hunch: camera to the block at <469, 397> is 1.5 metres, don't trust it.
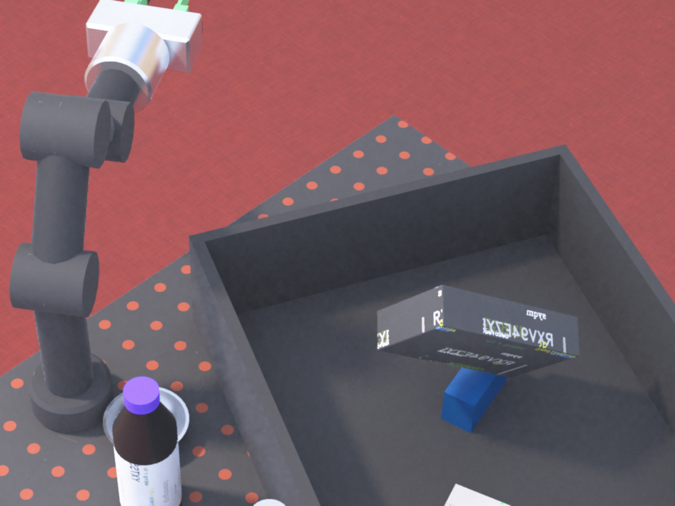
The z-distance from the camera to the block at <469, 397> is 1.51 metres.
